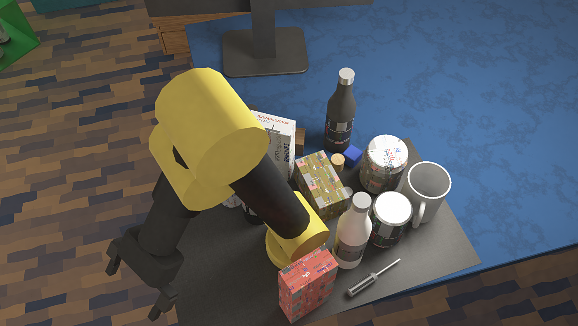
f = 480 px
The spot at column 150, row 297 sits 164.4 cm from the camera.
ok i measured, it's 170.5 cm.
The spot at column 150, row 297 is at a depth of 170.5 cm.
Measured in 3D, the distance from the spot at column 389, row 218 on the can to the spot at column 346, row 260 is 11.7 cm.
